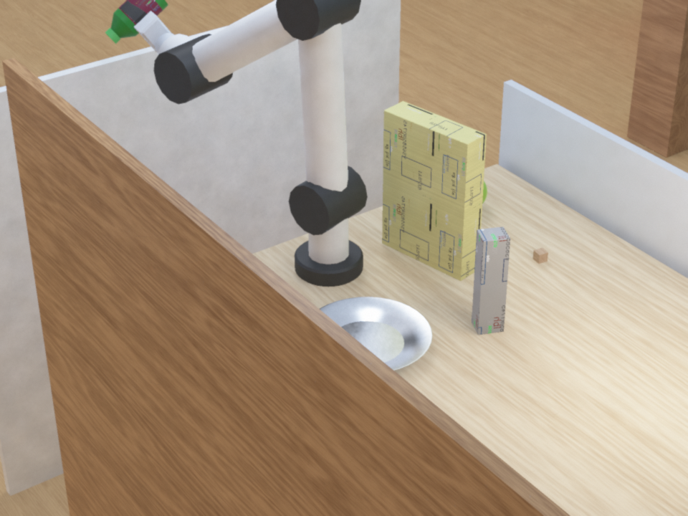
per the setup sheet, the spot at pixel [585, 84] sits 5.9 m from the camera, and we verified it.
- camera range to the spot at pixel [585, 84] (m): 5.9
